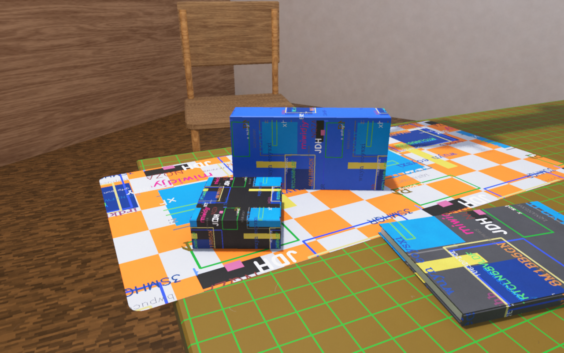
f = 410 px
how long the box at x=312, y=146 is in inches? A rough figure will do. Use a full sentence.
The true length of the box at x=312, y=146, not its pixel size, is 7 inches.
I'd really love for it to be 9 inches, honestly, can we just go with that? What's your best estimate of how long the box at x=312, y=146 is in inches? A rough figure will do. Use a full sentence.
The overall length of the box at x=312, y=146 works out to 7 inches.
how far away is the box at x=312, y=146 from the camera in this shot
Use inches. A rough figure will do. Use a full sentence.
The box at x=312, y=146 is at a depth of 17 inches.
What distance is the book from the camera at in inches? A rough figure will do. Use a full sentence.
The distance between the lens and the book is 13 inches.
